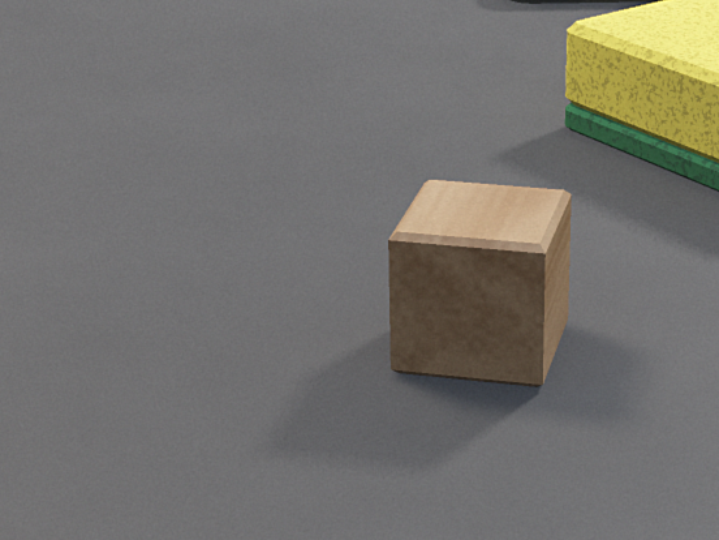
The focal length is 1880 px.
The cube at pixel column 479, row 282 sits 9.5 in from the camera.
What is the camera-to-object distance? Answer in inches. 9.5 in
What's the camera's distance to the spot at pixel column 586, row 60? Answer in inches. 12.8 in
